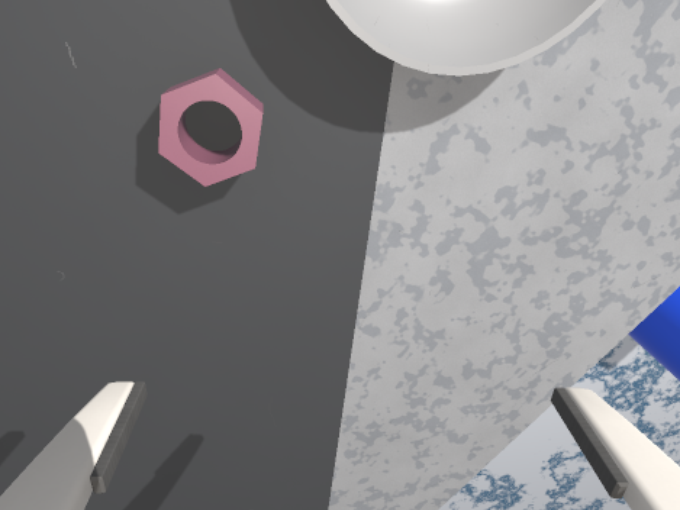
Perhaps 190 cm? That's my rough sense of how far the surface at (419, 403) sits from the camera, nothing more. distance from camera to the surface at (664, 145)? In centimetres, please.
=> around 24 cm
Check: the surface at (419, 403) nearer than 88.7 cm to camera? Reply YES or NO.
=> YES
